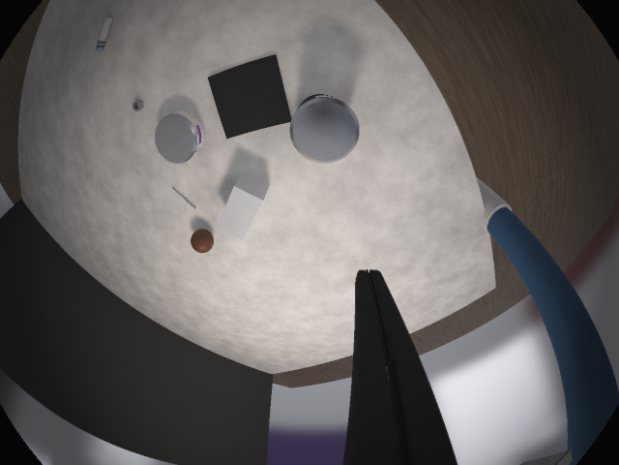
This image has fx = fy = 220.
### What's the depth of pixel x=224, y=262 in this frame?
about 48.8 centimeters

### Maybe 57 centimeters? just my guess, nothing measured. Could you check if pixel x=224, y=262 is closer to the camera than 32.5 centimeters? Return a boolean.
false

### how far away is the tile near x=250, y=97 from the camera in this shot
about 27.1 centimeters

